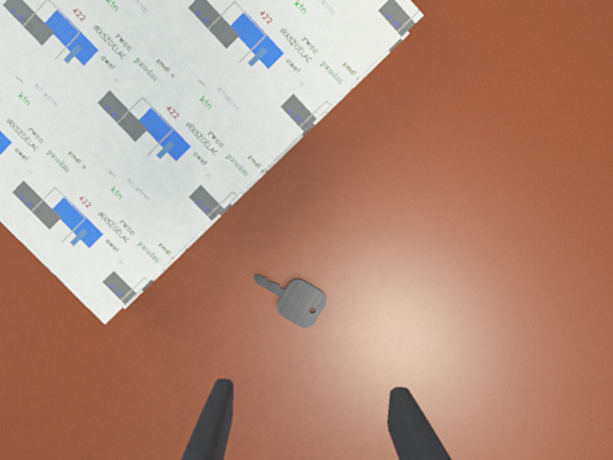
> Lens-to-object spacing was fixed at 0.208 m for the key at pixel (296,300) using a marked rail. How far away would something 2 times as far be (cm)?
41.6 cm.
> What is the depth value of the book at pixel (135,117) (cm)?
Approximately 17.7 cm.
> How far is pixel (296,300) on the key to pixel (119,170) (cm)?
Approximately 9.6 cm.
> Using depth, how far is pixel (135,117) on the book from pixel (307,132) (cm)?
Approximately 7.4 cm.
